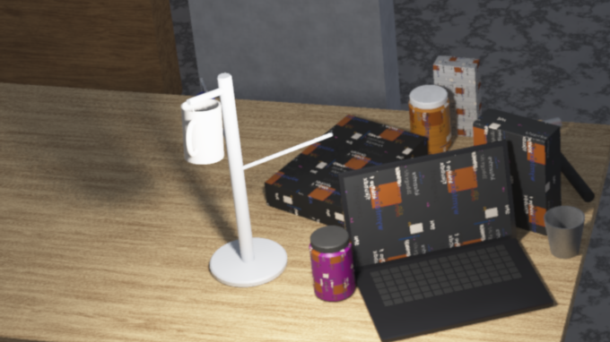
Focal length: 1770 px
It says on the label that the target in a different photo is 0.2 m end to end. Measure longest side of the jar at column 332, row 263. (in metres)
0.14
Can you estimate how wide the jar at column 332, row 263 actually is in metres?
0.07
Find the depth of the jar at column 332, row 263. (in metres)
3.22
